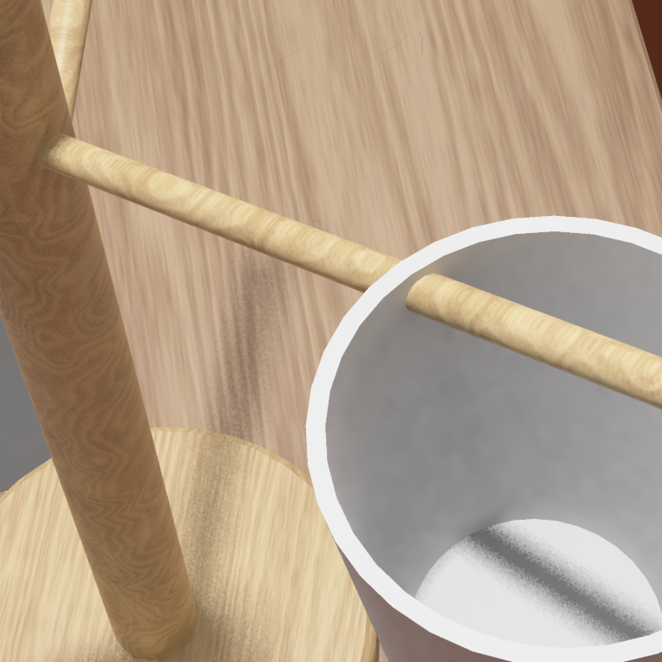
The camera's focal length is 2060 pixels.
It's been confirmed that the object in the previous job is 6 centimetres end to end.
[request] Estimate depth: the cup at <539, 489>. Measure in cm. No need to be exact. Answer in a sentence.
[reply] The scene depth at the cup at <539, 489> is 39 centimetres.
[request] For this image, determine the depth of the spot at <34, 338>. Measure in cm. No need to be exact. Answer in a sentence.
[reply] The camera is separated from the spot at <34, 338> by 45 centimetres.
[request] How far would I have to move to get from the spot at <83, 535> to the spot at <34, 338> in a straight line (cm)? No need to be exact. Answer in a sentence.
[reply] The straight-line distance between the spot at <83, 535> and the spot at <34, 338> is 11 centimetres.
